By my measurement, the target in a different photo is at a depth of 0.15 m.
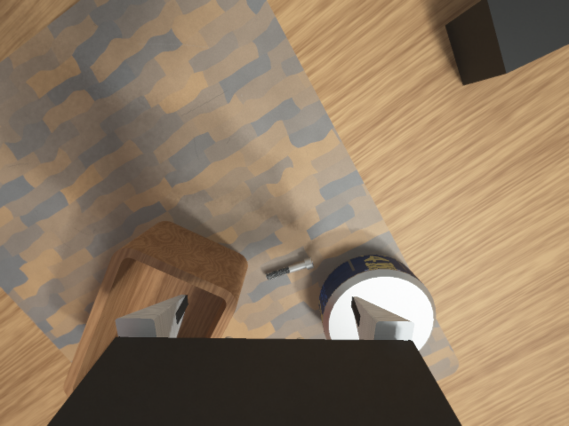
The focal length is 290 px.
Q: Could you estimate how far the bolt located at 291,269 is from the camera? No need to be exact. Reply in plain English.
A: Looks like 0.23 m.
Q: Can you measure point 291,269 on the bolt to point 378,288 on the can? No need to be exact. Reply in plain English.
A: ~0.07 m
